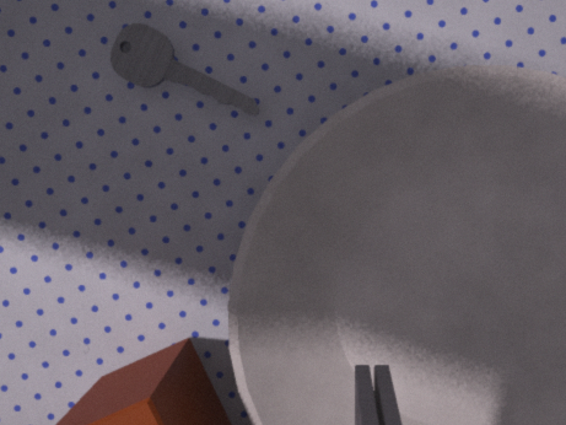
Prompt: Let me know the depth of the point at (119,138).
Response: 190 mm

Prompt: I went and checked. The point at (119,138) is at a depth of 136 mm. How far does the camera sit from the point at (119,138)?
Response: 136 mm

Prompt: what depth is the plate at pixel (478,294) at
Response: 133 mm

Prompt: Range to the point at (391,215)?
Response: 132 mm

